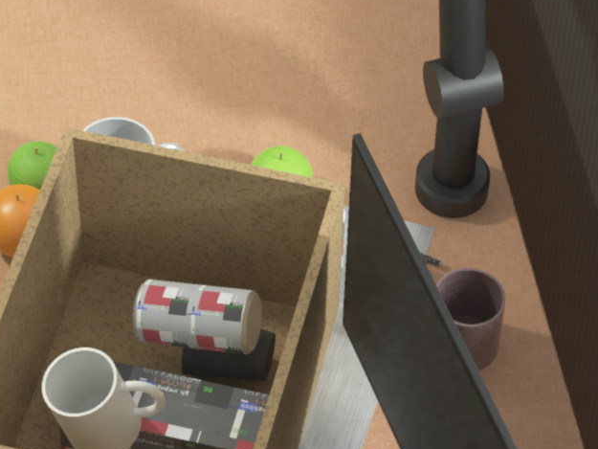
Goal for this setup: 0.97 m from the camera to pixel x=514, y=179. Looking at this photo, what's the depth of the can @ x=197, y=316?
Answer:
Measured from the camera, the can @ x=197, y=316 is 2.48 m away.
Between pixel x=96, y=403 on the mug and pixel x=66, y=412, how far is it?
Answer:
Between pixel x=96, y=403 on the mug and pixel x=66, y=412, the distance is 0.04 m.
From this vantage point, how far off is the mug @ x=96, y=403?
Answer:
The range from the camera to the mug @ x=96, y=403 is 2.48 m.
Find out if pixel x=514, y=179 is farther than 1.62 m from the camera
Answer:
yes
